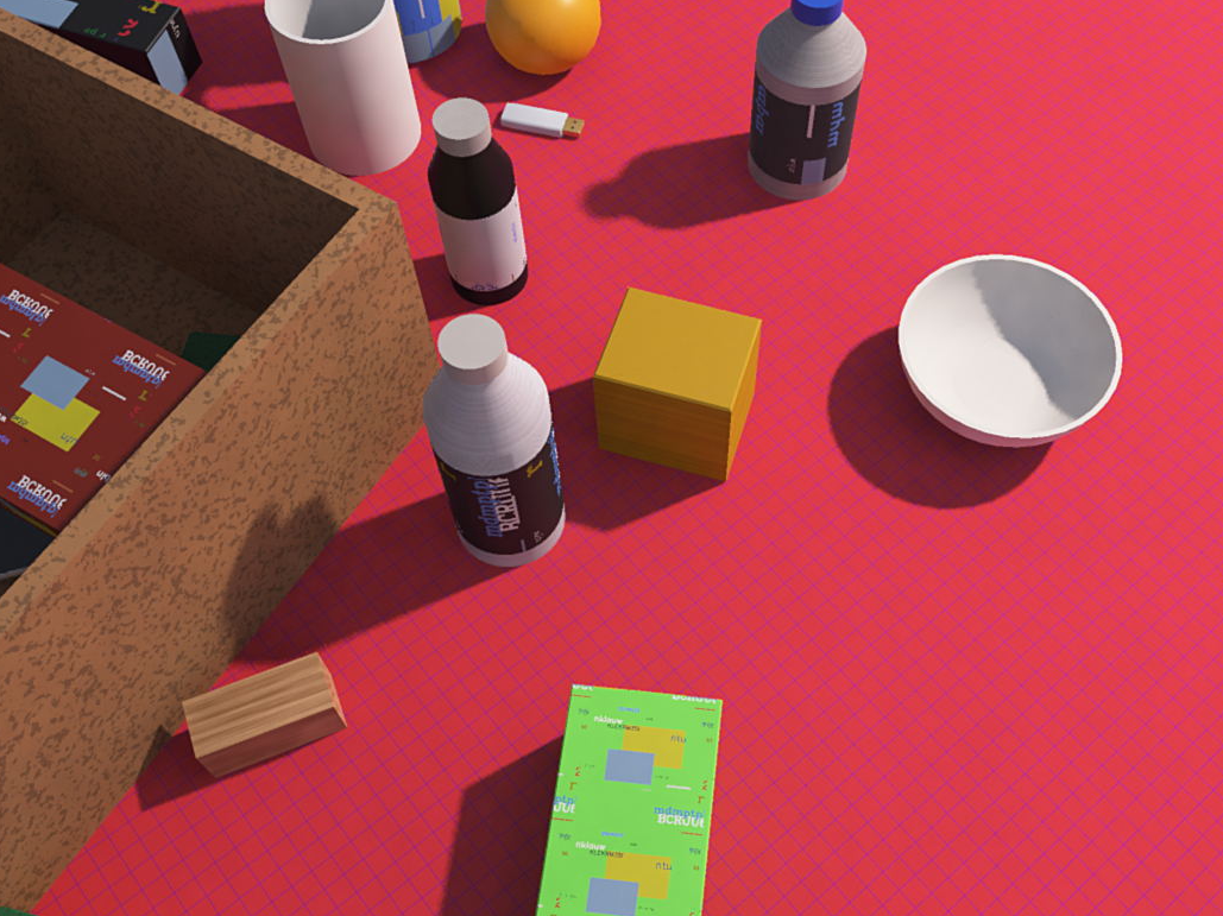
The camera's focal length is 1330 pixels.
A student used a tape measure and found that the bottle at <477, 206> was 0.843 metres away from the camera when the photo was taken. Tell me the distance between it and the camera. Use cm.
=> 84.3cm
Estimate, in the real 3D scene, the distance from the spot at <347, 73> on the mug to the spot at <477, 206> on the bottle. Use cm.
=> ~15.5cm
